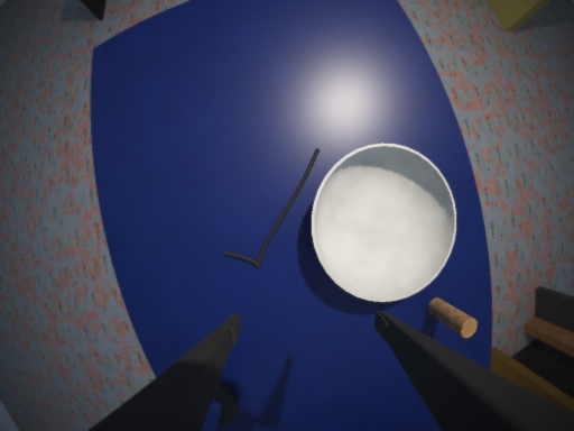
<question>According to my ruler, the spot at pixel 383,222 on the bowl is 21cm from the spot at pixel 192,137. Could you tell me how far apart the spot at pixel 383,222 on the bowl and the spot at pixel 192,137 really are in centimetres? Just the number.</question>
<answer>21</answer>
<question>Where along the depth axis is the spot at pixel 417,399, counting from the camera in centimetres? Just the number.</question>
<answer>24</answer>
